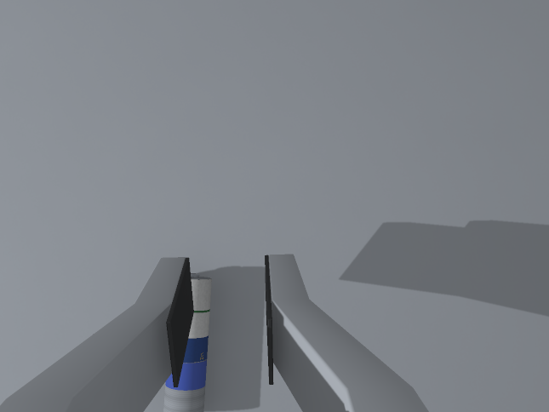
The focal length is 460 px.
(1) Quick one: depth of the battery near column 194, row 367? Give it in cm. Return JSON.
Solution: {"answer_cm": 15.9}
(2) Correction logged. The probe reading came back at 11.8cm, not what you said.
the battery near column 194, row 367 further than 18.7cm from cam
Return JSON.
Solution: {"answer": false}
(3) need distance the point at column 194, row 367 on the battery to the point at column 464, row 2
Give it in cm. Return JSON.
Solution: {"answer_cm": 13.1}
